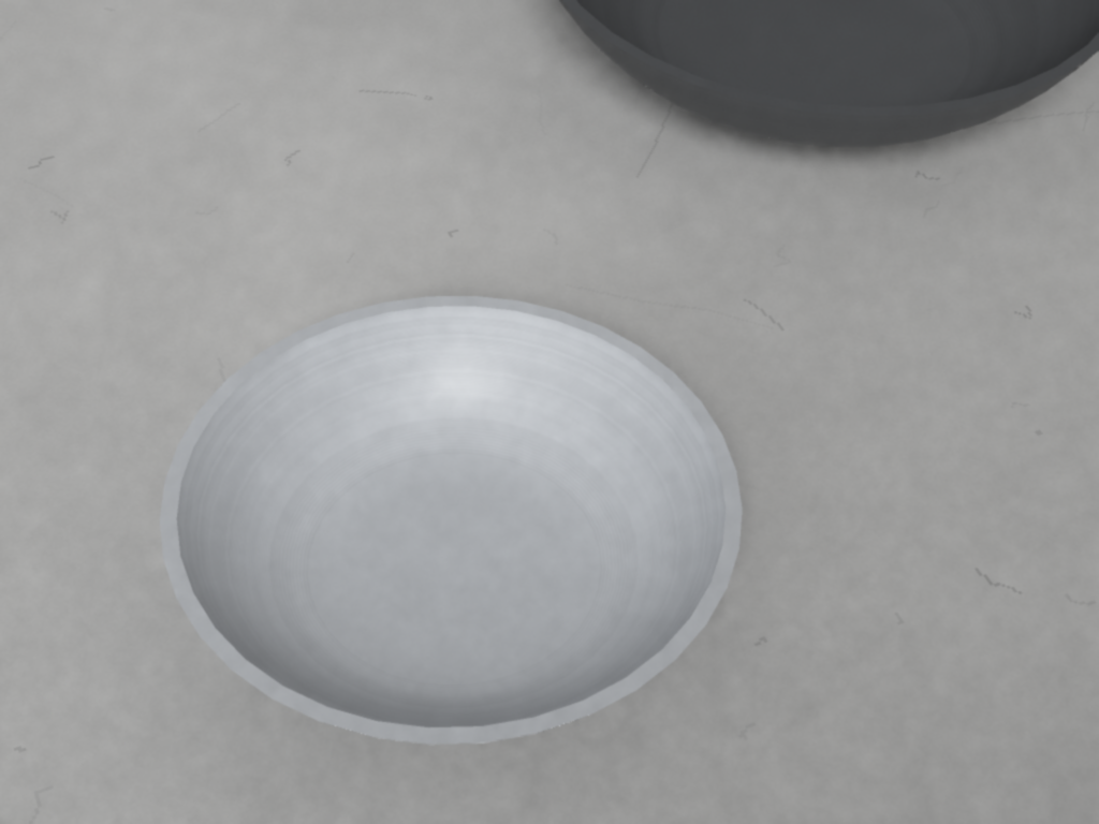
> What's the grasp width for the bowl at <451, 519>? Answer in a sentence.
My estimate is 104 mm.
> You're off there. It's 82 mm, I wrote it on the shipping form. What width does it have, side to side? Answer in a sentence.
The stated value is 82 mm.
